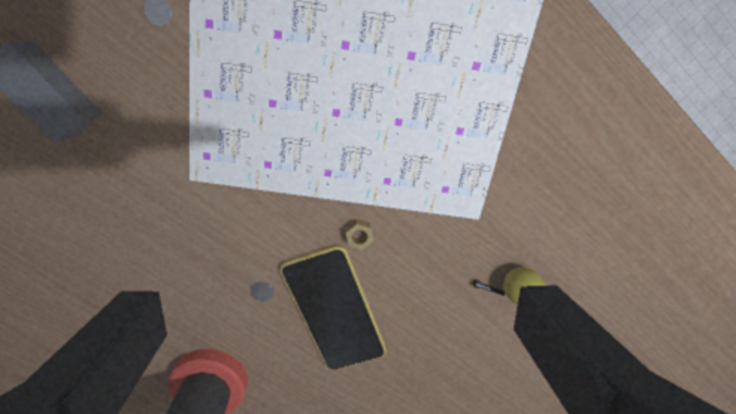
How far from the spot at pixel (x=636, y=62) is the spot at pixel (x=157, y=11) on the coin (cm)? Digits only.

42.4

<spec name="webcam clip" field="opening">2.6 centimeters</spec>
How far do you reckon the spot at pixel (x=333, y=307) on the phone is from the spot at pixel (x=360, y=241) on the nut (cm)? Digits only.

8.6

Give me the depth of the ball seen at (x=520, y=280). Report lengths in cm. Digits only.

39.6

